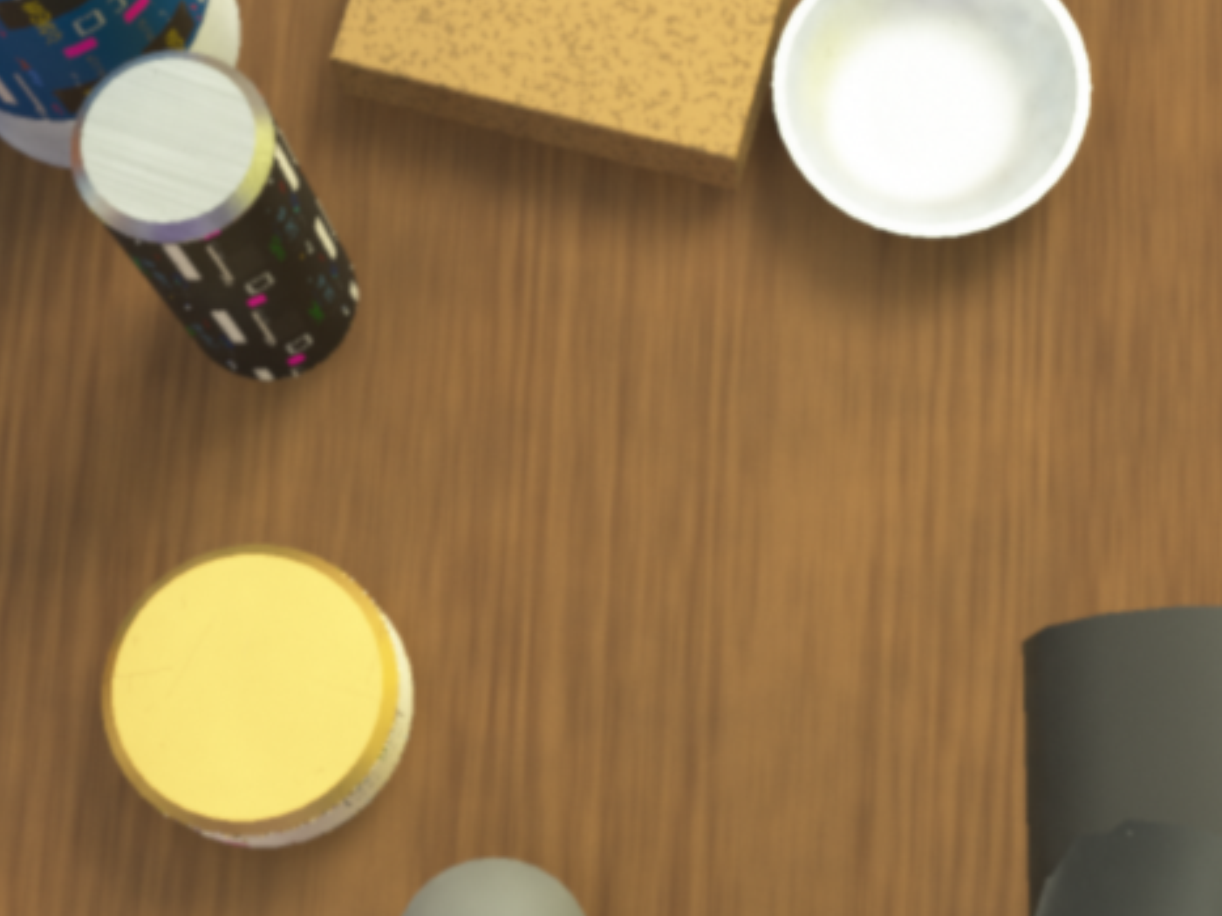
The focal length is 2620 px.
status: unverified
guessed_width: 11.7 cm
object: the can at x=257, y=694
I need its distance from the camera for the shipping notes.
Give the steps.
True size ≈ 8.8 cm
Edges: (149, 588), (365, 805)
Apparent size = √((365 − 149)² + (805 − 588)²) = 306 px
Depth = focal length × true size ÷ apparent size = 2620 × 8.8 ÷ 306 = 75.3 cm
